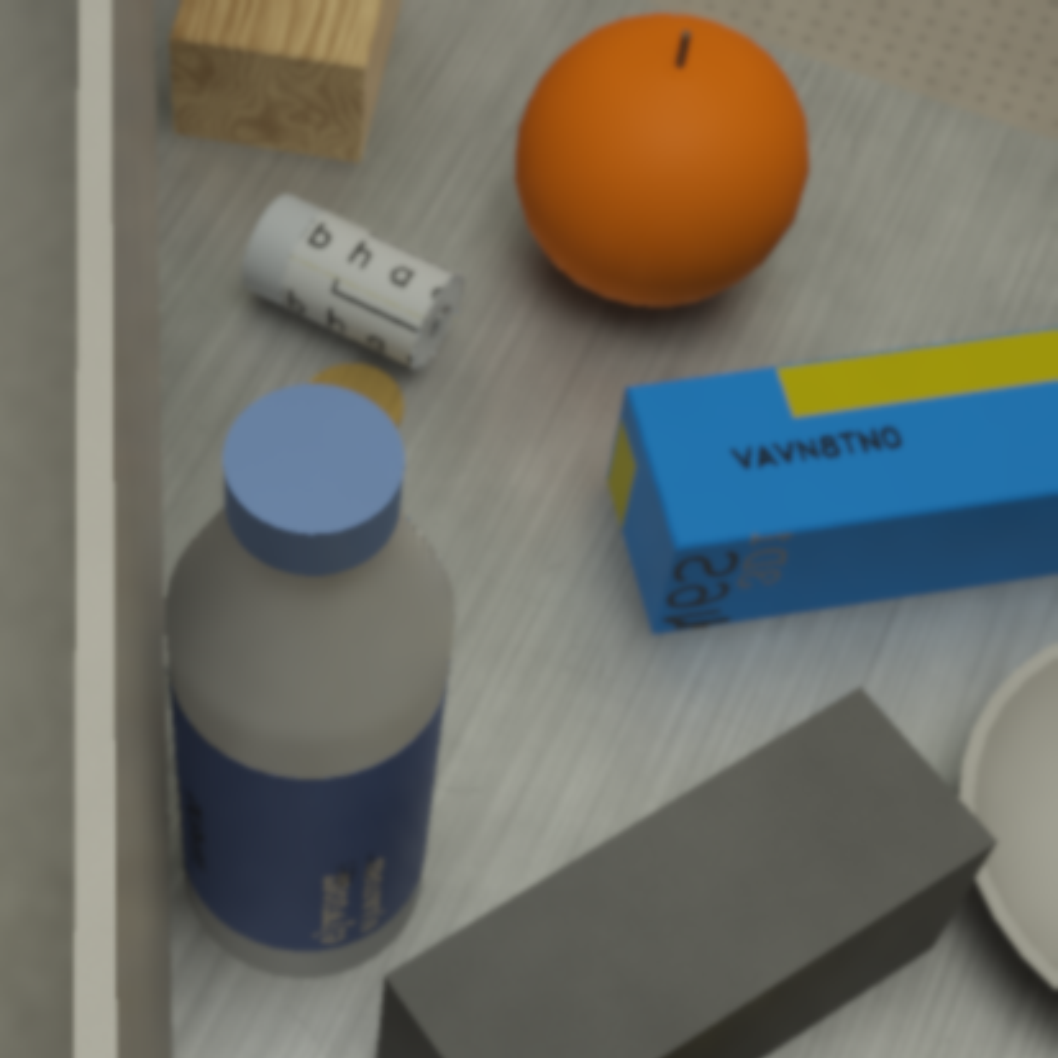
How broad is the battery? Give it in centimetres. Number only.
2.5
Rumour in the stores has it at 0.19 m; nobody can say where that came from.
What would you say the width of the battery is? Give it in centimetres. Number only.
2.5
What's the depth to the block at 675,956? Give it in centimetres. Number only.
46
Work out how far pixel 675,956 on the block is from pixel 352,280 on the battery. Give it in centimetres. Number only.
20.2
